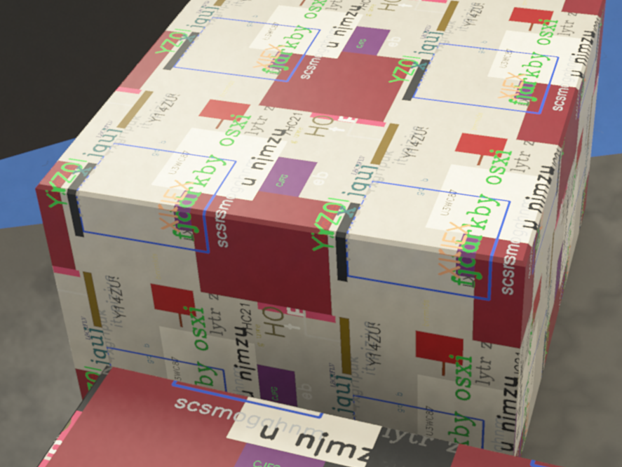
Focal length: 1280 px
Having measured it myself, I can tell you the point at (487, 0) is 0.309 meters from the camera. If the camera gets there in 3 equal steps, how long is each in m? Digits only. 0.103
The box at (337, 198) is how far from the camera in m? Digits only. 0.248
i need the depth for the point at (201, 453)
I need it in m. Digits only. 0.229
